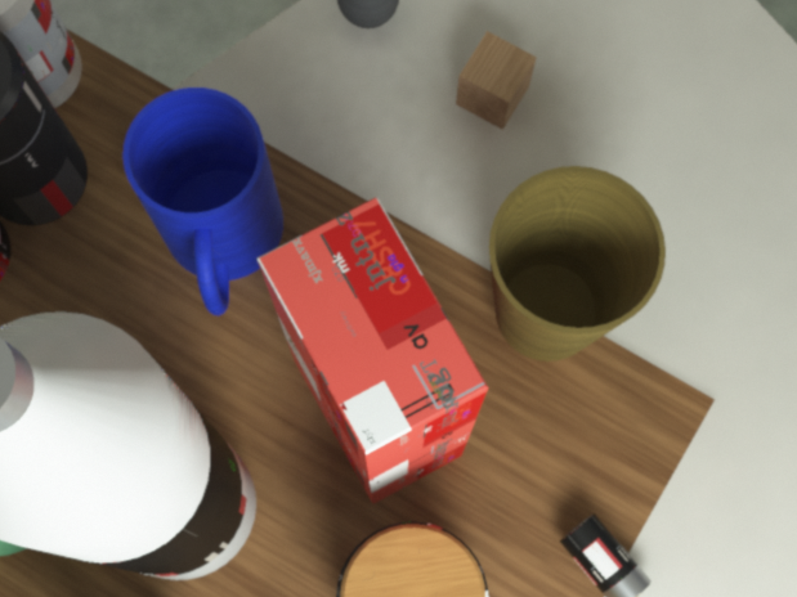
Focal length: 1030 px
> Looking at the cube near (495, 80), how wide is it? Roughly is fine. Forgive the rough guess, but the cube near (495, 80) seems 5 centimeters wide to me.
~4 centimeters
